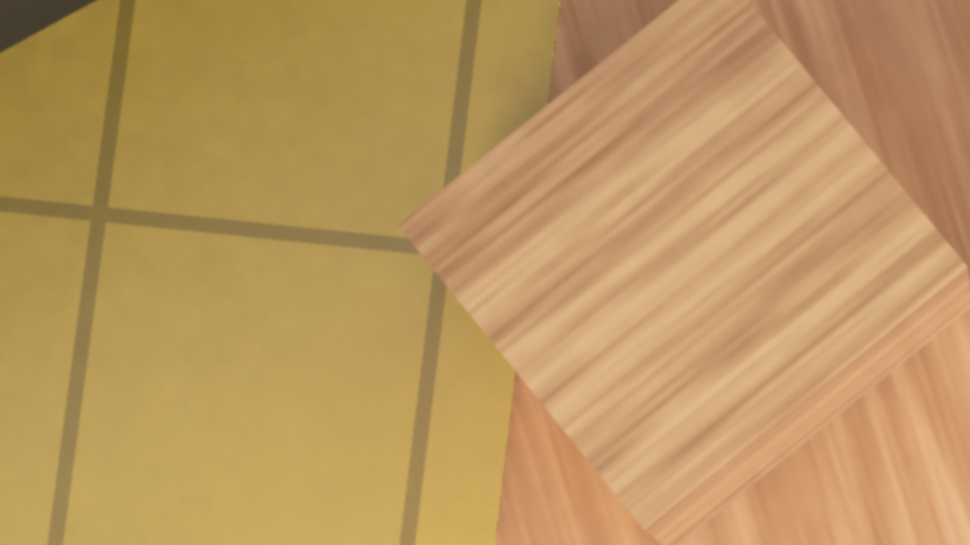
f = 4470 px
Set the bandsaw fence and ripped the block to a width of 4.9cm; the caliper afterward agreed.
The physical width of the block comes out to 4.9cm.
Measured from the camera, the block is 53.2cm away.
